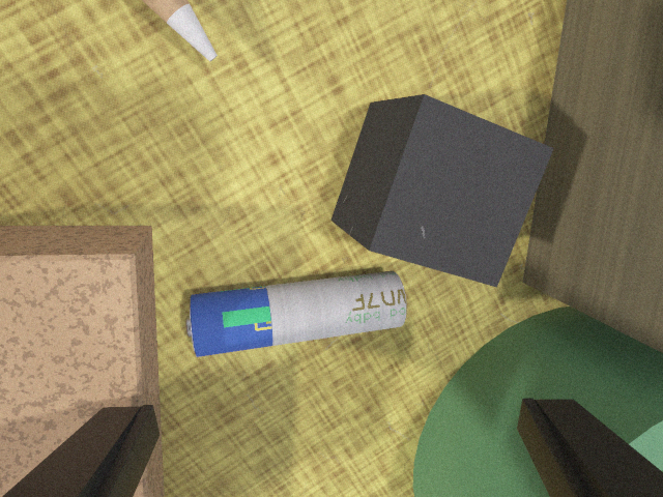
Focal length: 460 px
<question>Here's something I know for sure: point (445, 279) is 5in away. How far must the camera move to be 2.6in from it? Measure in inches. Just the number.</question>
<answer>2.4</answer>
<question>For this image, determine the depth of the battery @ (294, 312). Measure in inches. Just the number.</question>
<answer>4.1</answer>
